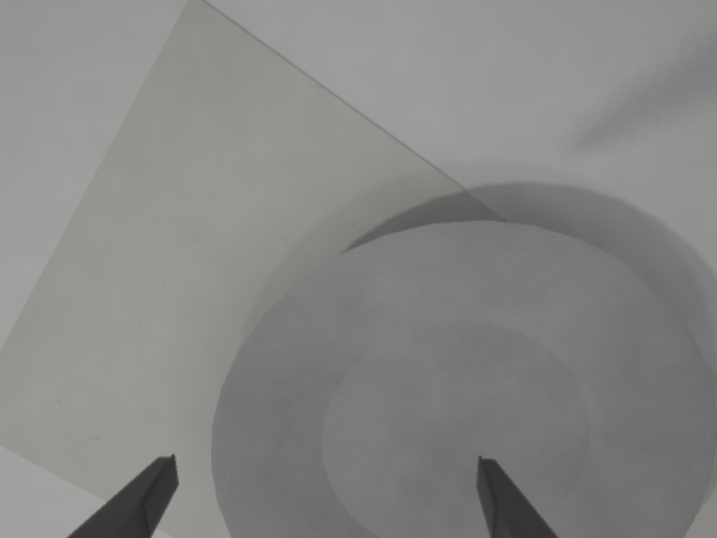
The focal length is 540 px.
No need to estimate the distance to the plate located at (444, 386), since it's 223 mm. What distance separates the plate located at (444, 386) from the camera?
223 mm
